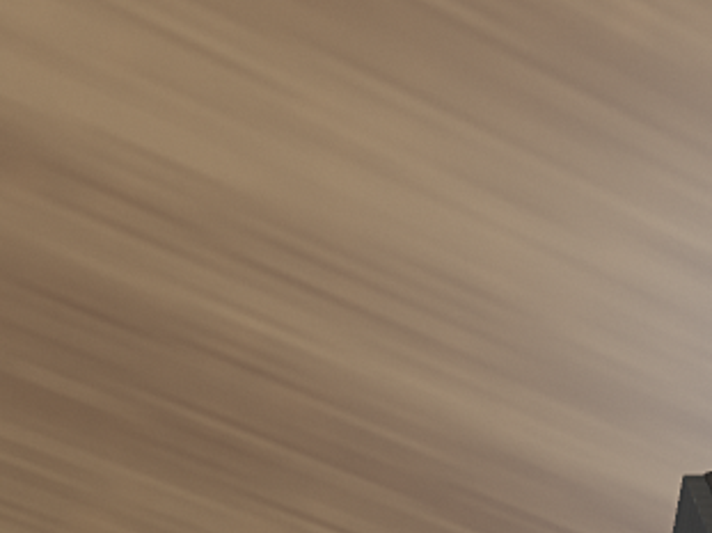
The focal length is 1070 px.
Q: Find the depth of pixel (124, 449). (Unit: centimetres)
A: 20.2 centimetres
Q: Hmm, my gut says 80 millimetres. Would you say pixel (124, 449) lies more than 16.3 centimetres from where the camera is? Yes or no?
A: Yes
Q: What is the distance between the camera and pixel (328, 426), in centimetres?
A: 19.9 centimetres
